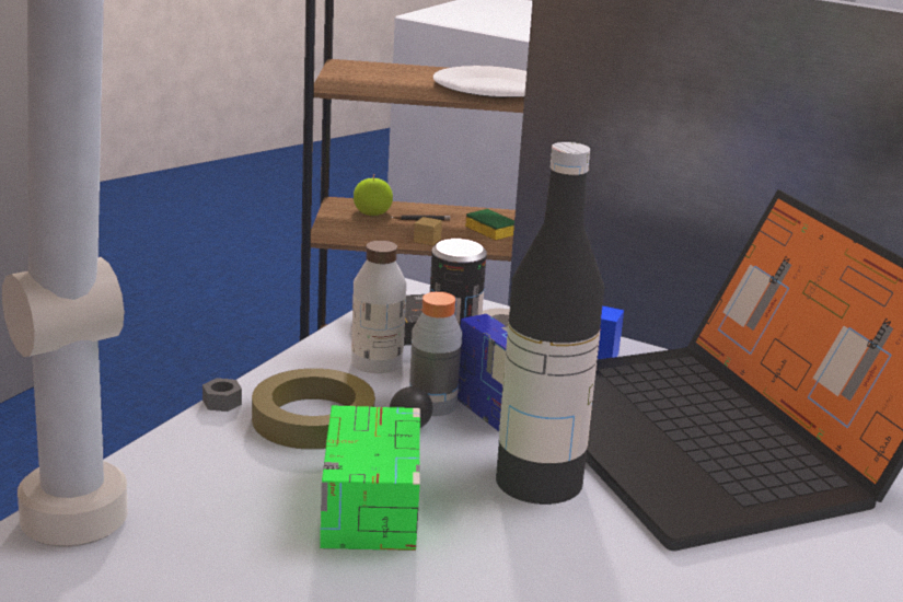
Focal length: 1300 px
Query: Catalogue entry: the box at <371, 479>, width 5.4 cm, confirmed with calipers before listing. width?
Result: 5.4 cm
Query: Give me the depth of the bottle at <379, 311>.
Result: 92.5 cm
